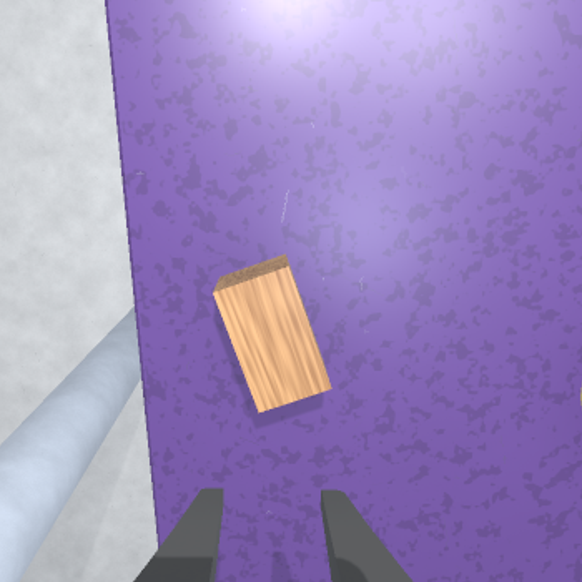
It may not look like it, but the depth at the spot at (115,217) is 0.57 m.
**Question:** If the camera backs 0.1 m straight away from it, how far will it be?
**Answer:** 0.67 m

